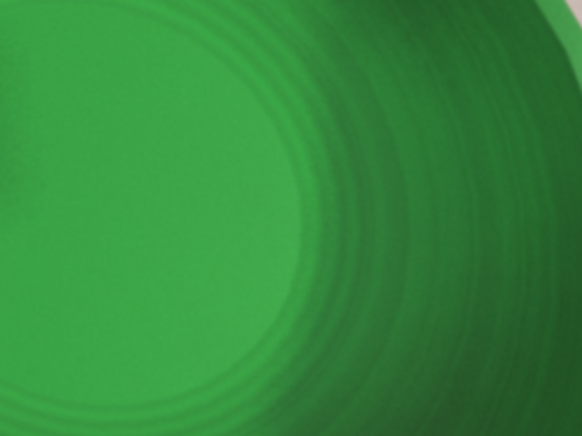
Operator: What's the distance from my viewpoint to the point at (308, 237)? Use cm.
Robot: Around 20.8 cm.
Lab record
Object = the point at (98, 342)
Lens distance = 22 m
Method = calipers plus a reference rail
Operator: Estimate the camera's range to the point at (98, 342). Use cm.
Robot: Roughly 22 cm. The 22 m figure must have the wrong number or unit.
